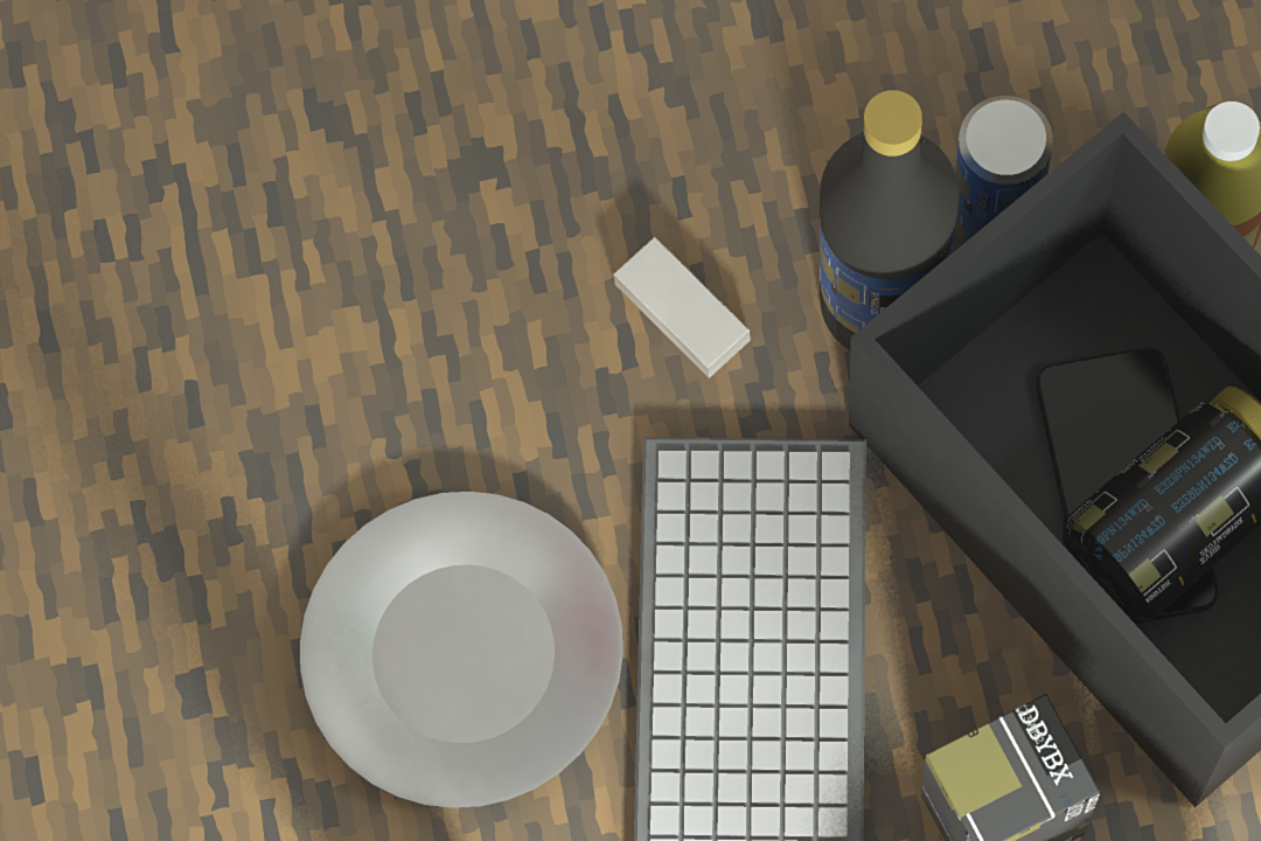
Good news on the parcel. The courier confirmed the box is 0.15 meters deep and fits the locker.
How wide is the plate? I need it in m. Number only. 0.18
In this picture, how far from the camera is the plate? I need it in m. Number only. 2.23
